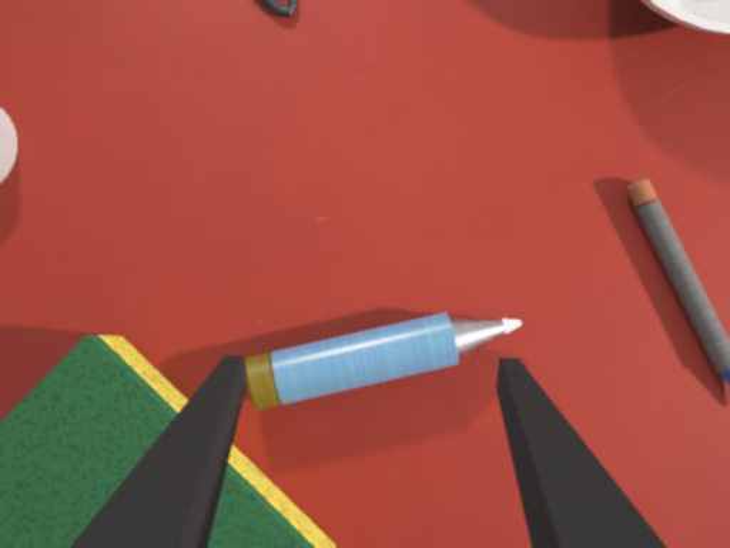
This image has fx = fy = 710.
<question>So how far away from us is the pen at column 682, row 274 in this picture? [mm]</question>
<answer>248 millimetres</answer>
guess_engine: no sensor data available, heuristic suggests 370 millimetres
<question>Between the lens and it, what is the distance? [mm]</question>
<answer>248 millimetres</answer>
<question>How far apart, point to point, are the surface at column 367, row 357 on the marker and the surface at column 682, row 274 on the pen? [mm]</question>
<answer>114 millimetres</answer>
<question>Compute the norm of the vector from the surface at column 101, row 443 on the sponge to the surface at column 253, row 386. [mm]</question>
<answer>49 millimetres</answer>
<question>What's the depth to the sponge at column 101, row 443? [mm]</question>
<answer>219 millimetres</answer>
